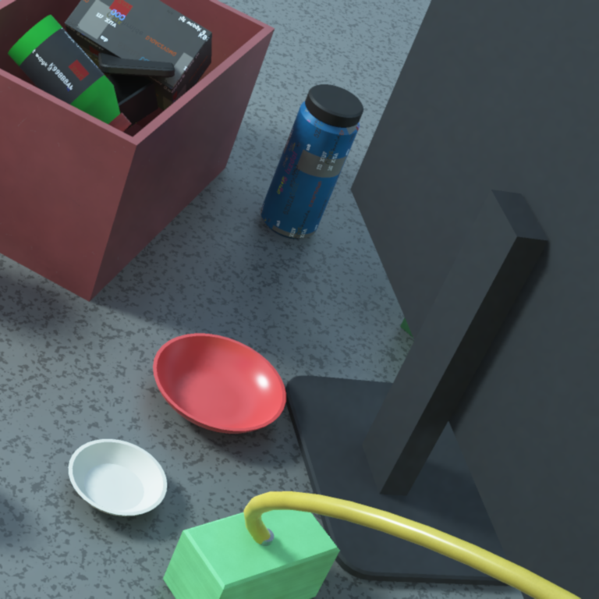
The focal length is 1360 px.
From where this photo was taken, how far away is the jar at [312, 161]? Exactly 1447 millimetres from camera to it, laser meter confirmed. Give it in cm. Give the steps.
Depth = 144.7 cm (your figure)
No estimate is needed, so the answer is 144.7 cm.
